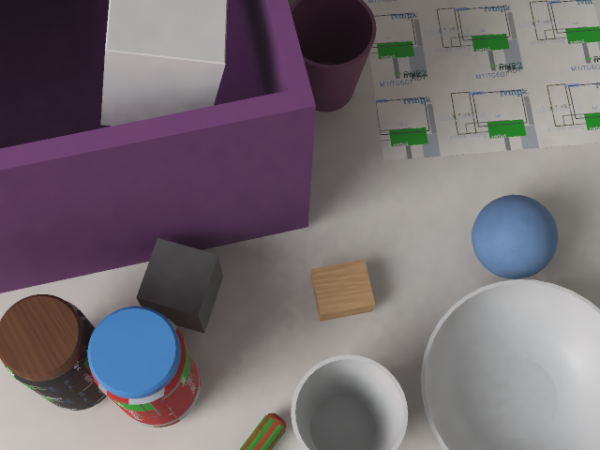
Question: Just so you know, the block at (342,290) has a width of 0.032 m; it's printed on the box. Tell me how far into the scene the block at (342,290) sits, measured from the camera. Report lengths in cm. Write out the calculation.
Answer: Actual size ≈ 3.2 cm, as given
Endpoints: (314, 295), (370, 284)
Size in the image = √((370 - 314)² + (295 - 284)²) = 57 px
Focal length ≈ 930 px
Distance = focal length · actual size / size in the image = 930 · 3.2 / 57 = 52.2 cm
